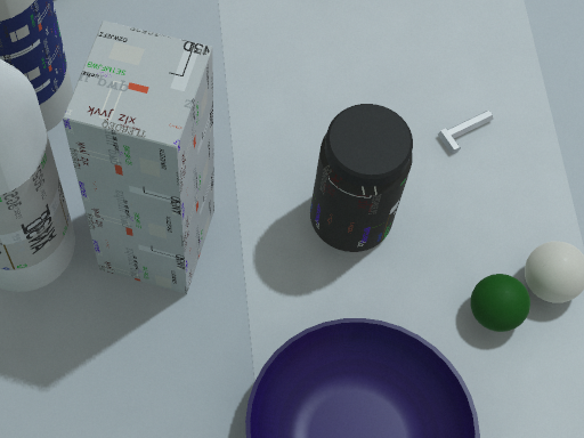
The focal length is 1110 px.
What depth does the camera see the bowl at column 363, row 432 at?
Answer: 75.3cm
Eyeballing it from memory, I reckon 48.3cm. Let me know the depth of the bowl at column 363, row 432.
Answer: 75.3cm
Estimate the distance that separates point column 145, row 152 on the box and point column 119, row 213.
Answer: 9.5cm
